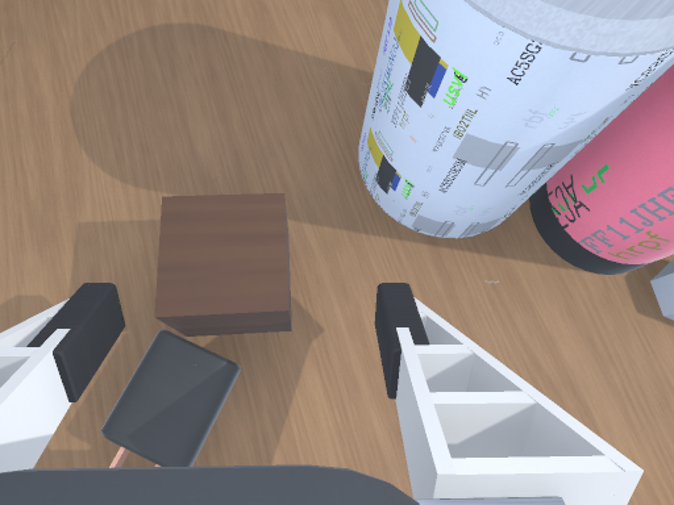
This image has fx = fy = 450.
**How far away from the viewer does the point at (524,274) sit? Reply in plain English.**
Roughly 18.5cm.

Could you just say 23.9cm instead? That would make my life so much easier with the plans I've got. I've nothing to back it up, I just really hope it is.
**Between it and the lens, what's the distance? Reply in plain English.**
Roughly 18.5cm.

